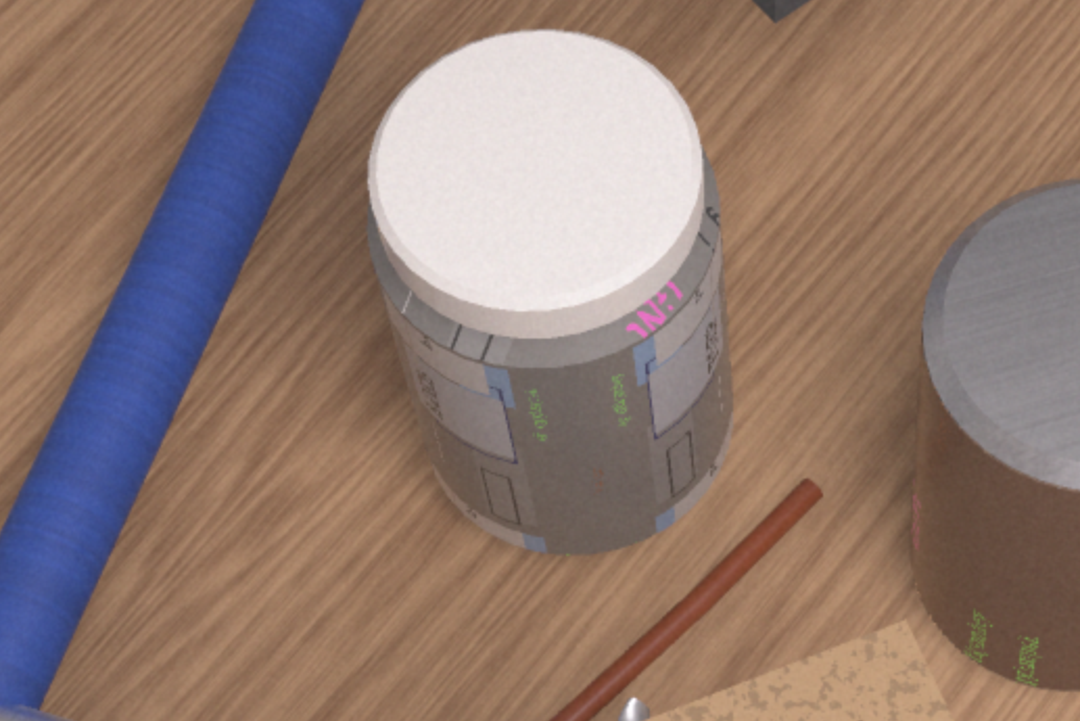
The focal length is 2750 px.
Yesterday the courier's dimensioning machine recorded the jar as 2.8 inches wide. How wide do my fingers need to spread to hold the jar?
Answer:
2.8 inches
